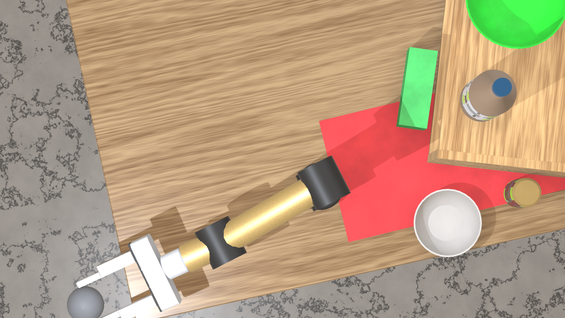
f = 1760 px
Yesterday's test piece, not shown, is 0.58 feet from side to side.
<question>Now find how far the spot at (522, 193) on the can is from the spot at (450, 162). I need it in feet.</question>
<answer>0.5 feet.</answer>
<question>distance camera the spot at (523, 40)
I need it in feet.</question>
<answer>10.1 feet.</answer>
